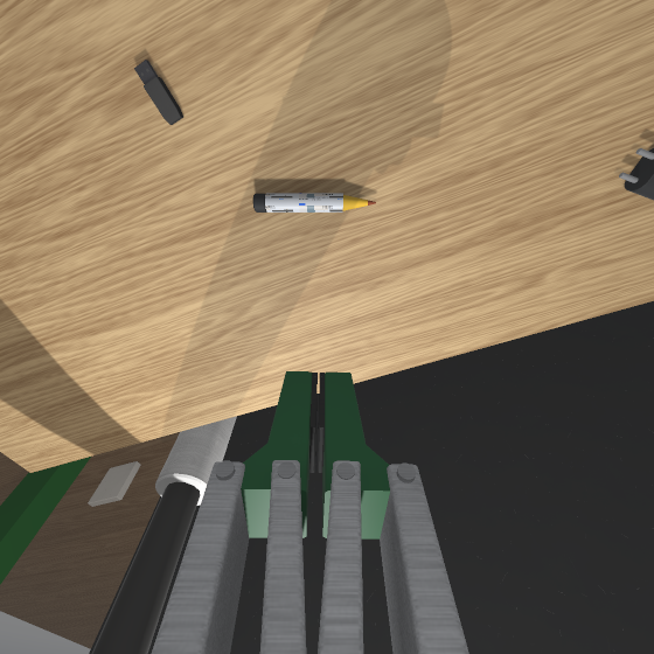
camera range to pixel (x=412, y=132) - 28 centimeters
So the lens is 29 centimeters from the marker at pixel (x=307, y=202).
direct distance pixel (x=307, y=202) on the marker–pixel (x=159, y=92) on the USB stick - 14 centimeters
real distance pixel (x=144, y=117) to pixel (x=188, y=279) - 15 centimeters
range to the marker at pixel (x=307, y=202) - 29 centimeters
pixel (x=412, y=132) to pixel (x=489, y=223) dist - 11 centimeters
